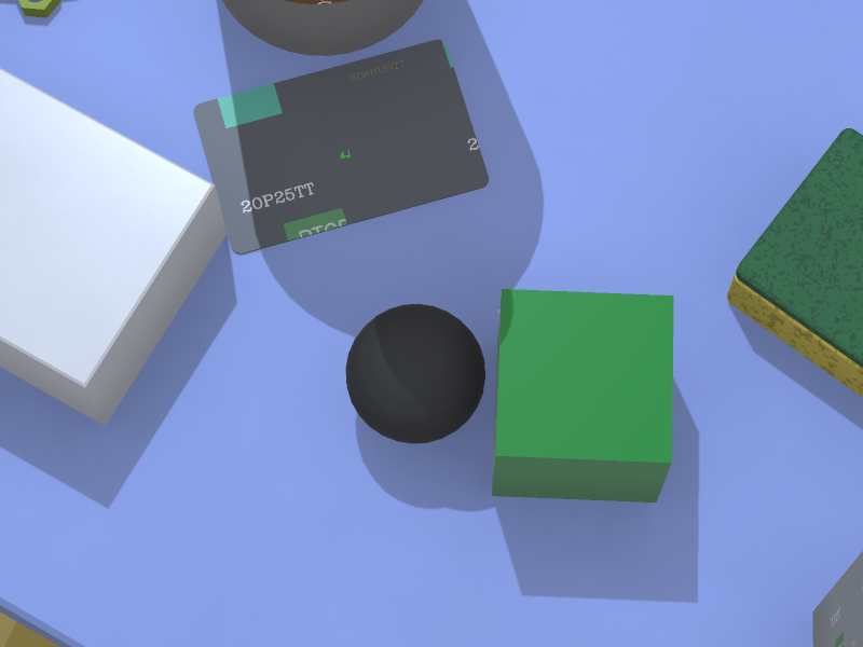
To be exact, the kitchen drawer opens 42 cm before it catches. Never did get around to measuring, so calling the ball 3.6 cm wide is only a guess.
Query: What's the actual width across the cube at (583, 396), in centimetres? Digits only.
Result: 5.1
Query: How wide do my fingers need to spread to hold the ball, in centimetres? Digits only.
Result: 4.2
